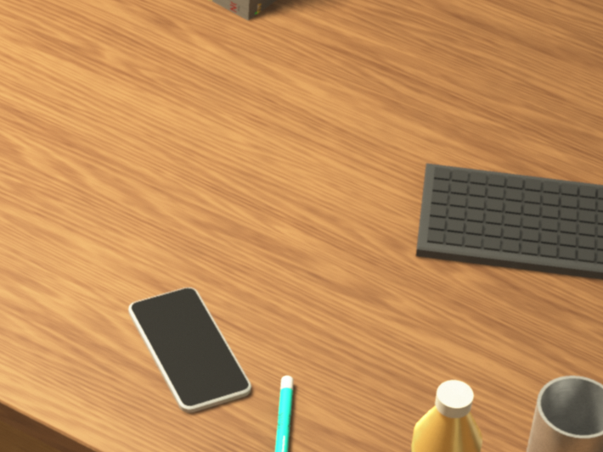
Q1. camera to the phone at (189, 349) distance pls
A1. 1.91 m.

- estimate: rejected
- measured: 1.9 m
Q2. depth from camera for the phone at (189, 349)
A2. 1.9 m.

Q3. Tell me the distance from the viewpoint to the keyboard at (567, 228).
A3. 2.04 m.

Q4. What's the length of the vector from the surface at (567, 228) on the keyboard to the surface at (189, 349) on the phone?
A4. 0.41 m.

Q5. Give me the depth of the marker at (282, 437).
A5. 1.83 m.

